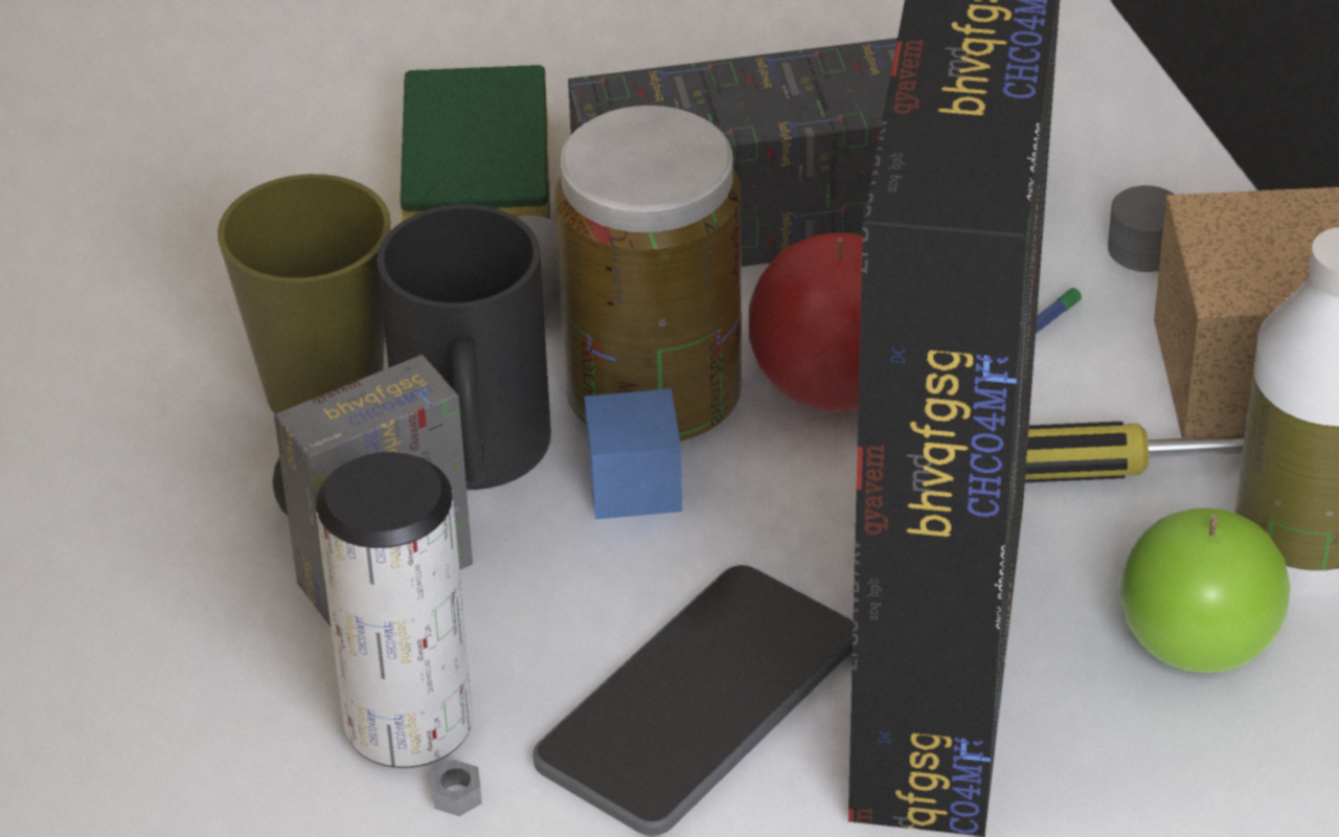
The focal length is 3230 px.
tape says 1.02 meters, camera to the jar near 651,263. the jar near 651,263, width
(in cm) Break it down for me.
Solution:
Depth ≈ 102.0 cm (as stated)
Edges: (560, 274), (740, 272)
Size in pixels = √((740 − 560)² + (274 − 272)²) = 180 px
Real size = depth × size in pixels / focal length = 102.0 × 180 / 3230 = 5.7 cm
